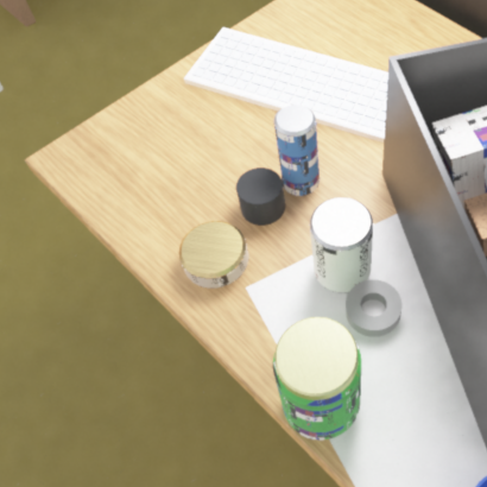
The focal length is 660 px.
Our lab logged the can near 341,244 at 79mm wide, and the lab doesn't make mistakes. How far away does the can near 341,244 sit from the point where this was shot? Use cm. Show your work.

Real span: about 7.9 cm (from the question)
Edge pixels: (311, 245), (371, 245)
Span in pixels = 371 - 311 = 60 px
Distance = focal length * real span / span in pixels = 660 * 7.9 / 60 = 86.9 cm
